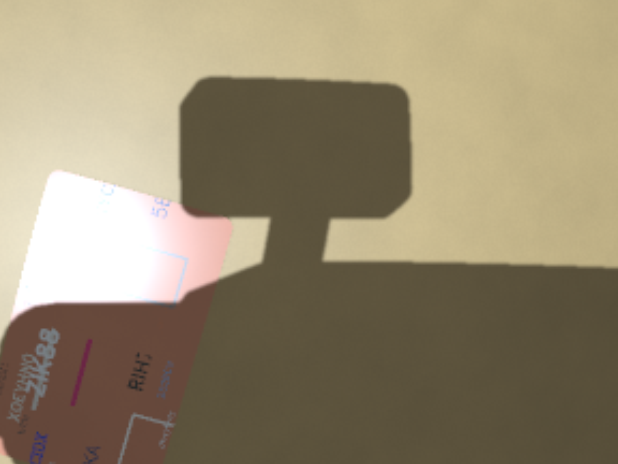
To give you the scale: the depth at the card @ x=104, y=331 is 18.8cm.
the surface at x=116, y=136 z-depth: 18.8cm
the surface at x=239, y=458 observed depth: 19.8cm
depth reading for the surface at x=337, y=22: 20.1cm
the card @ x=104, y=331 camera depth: 18.8cm
